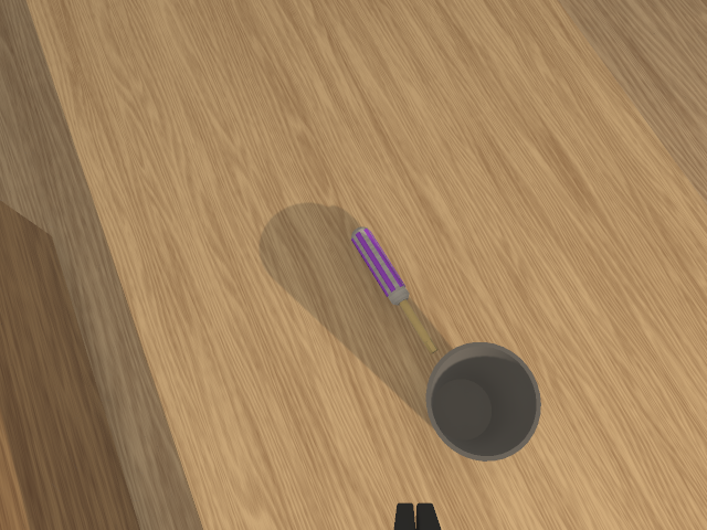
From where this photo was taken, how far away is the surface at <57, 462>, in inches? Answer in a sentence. The surface at <57, 462> sits about 33.6 in away.
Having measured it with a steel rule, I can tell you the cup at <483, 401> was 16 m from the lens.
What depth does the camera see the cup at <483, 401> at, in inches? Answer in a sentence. That 16 m doesn't fit this picture. I'd estimate 16 in.
